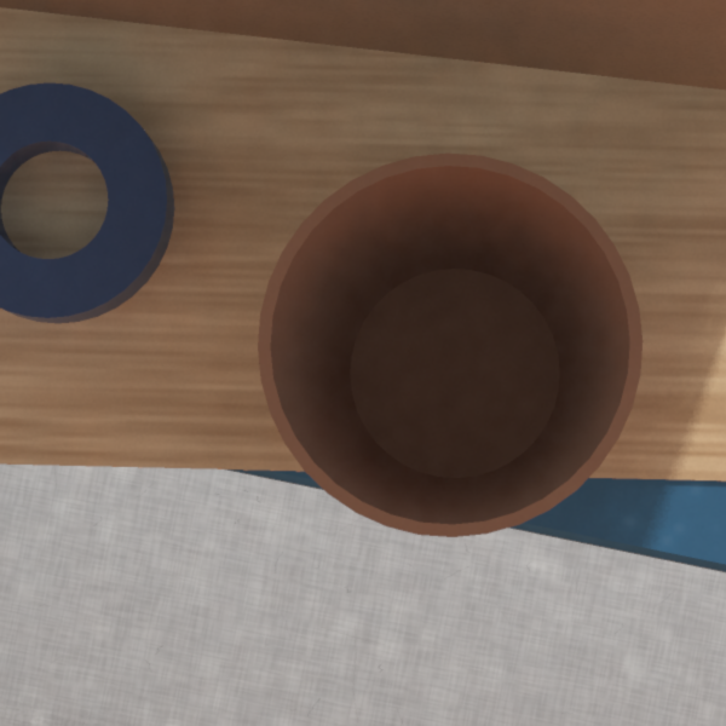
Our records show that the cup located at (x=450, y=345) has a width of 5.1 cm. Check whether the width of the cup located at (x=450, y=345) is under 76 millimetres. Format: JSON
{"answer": true}

